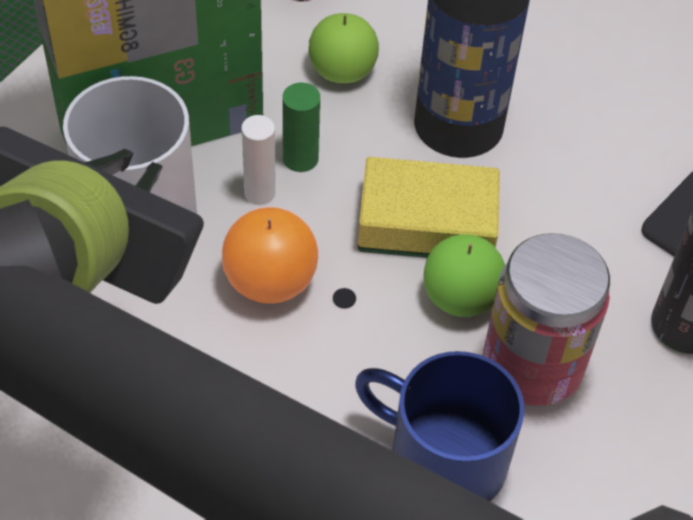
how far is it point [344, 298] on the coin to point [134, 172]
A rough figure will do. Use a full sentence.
The 3D distance between point [344, 298] on the coin and point [134, 172] comes to 7in.
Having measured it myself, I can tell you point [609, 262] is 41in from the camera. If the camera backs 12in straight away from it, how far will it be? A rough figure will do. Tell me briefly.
Going by the figure you gave, it's 53in.
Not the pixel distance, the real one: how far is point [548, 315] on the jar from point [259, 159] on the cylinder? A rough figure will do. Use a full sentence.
The segment joining point [548, 315] on the jar and point [259, 159] on the cylinder has a length of 11in.
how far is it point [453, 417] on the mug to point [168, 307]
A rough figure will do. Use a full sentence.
A straight line from point [453, 417] on the mug to point [168, 307] would be 9in long.
